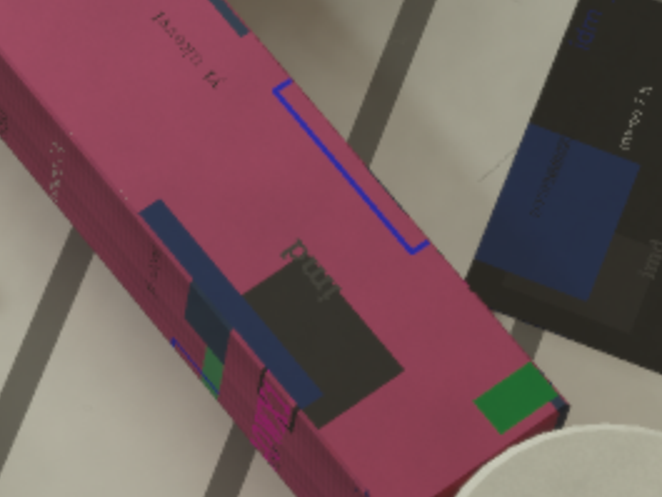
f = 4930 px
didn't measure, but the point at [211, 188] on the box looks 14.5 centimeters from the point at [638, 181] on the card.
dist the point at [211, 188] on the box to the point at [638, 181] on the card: 10.5 centimeters
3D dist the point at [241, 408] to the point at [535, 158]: 9.3 centimeters
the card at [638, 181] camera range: 107.6 centimeters
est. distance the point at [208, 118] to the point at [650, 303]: 10.7 centimeters
